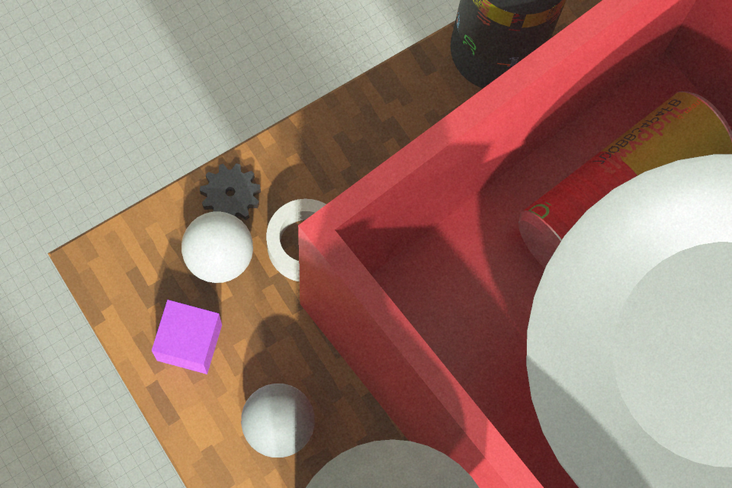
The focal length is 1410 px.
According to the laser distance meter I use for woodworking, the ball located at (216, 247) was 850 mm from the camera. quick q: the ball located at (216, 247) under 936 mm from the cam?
yes

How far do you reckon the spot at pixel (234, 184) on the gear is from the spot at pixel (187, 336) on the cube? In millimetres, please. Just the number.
110

